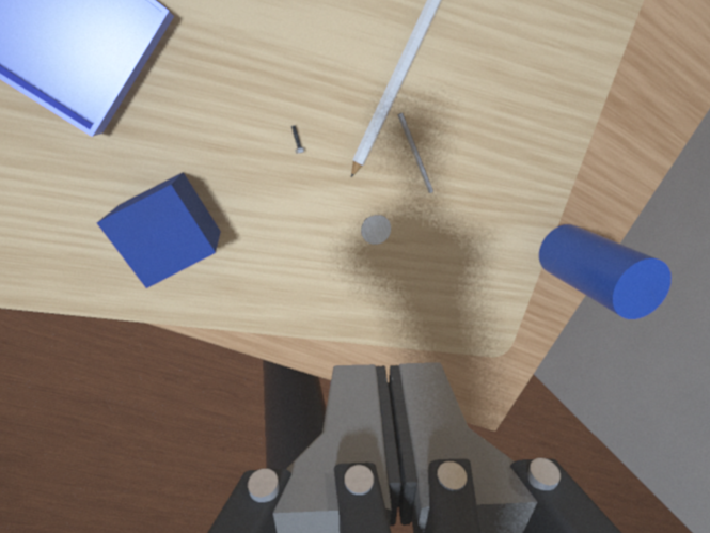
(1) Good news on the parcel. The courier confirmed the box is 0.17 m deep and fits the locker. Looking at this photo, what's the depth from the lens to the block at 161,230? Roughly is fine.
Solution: 0.27 m
